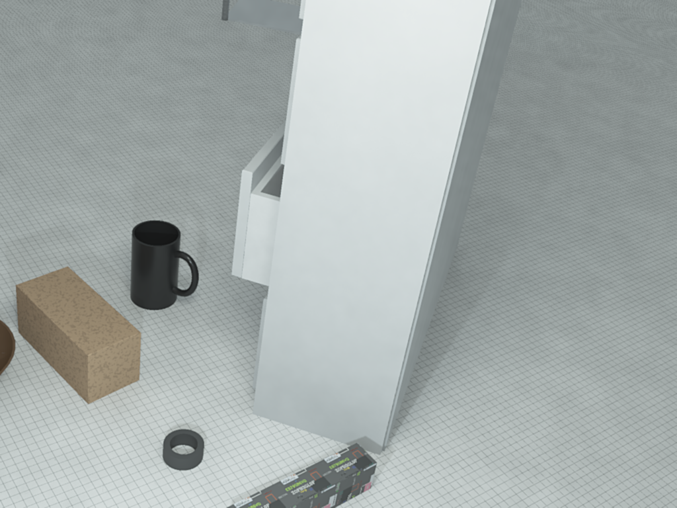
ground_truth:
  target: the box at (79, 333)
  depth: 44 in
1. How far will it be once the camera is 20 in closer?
24 in.
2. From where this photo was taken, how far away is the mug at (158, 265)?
49.5 in.
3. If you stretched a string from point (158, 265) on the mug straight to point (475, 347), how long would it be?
18.1 in.
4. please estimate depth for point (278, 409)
45 in.
